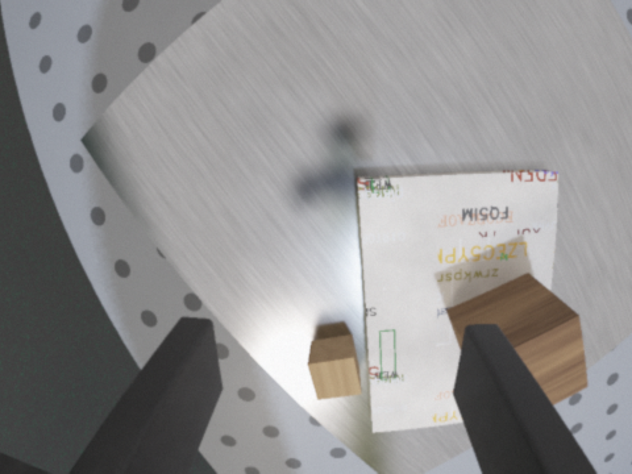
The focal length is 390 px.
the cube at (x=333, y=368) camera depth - 21.5 centimetres
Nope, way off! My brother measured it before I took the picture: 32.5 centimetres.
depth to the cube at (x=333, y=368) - 32.5 centimetres
